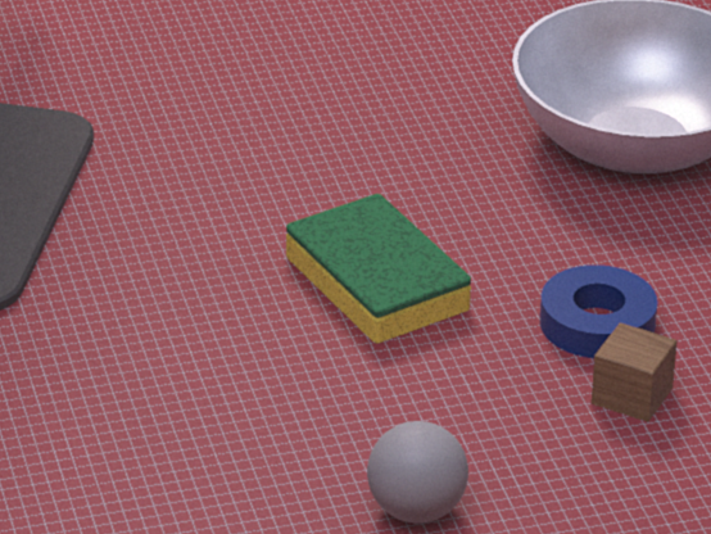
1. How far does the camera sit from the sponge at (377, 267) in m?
About 1.99 m
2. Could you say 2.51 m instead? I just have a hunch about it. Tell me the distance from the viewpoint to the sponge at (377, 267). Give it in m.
About 1.99 m
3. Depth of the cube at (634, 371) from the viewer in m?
About 1.89 m
